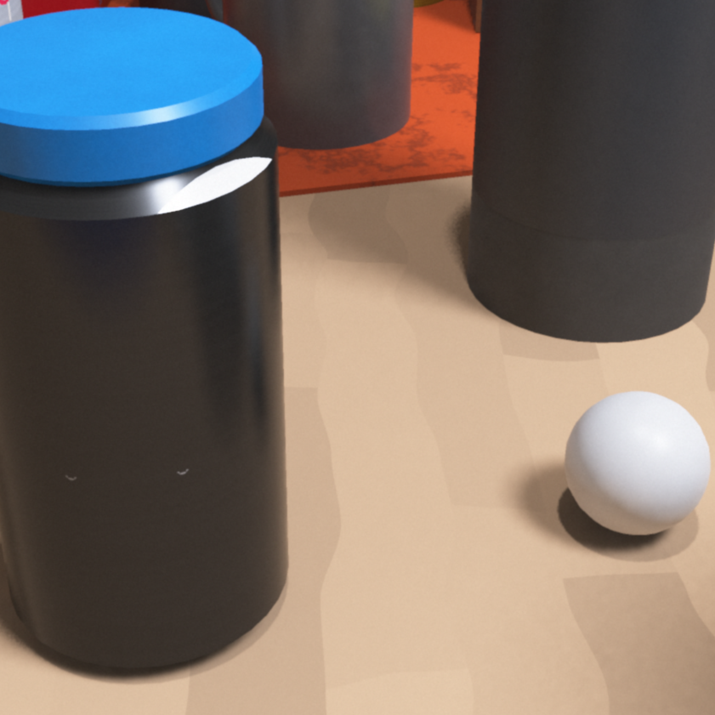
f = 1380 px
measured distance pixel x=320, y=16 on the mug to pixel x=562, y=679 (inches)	12.7
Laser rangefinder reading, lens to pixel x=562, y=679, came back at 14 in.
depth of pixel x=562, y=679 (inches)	14
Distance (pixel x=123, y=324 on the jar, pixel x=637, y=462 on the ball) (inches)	6.2
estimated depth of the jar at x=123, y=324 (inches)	11.6
